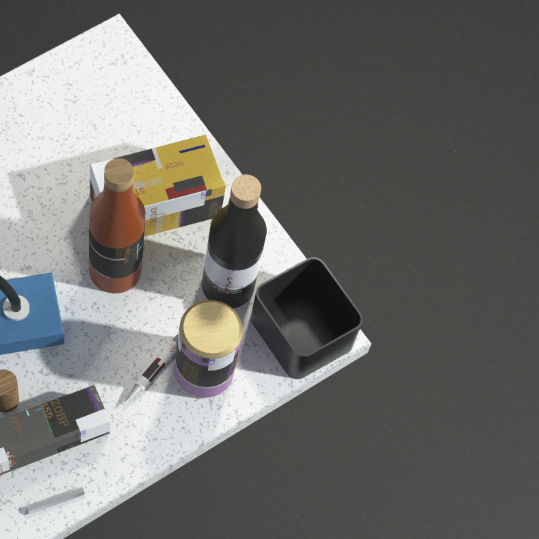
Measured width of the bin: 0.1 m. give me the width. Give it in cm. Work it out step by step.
Actual size = 10.0 cm (from the question)
There's nothing to calculate: the width is 10.0 cm.
